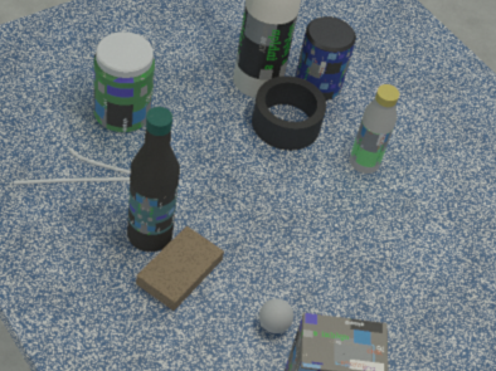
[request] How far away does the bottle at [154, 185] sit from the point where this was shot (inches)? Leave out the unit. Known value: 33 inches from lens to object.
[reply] 33
